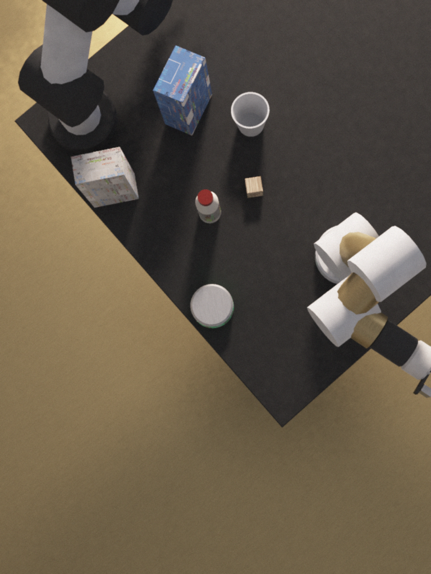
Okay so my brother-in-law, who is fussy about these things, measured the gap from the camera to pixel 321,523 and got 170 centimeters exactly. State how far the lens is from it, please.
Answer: 170 centimeters
